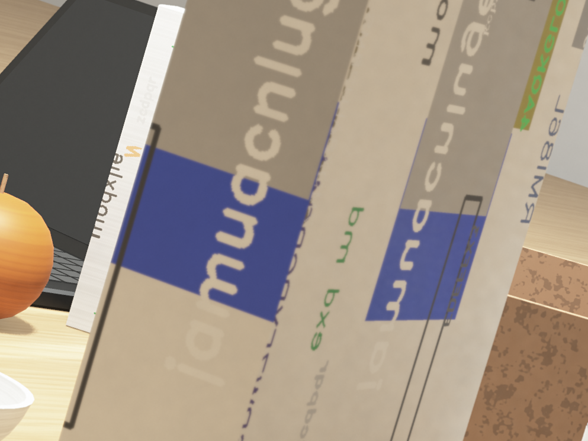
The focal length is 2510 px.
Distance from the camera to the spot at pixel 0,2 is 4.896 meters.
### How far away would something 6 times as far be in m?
29.376 meters.

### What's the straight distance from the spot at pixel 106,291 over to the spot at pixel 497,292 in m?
Roughly 0.196 meters.

